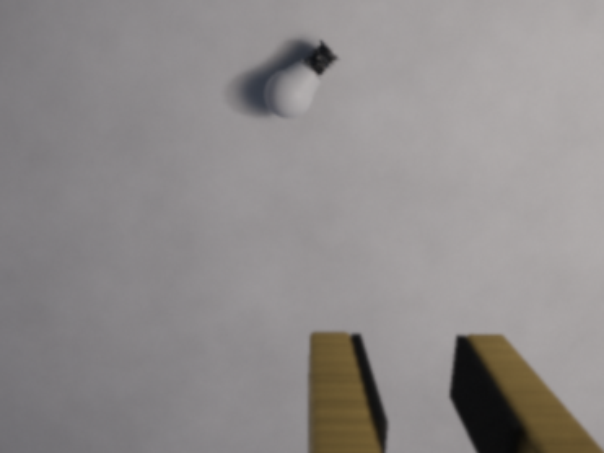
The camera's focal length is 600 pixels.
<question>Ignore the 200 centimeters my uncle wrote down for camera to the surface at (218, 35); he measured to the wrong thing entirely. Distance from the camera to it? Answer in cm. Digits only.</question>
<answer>35</answer>
